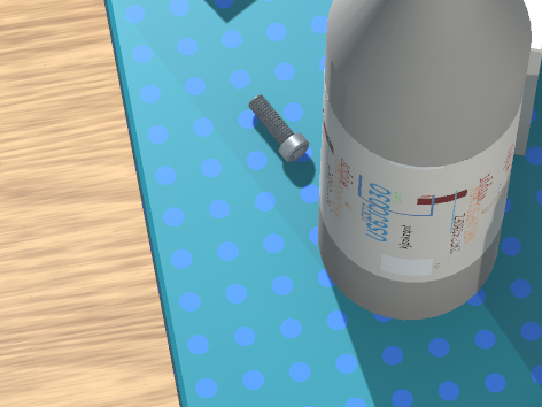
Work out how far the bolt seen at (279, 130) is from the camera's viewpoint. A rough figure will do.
Approximately 1.4 m.

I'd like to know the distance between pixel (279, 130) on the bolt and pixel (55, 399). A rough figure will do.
Approximately 0.9 m.

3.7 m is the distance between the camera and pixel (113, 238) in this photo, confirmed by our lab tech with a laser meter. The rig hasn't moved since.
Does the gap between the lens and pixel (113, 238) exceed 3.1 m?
Yes.

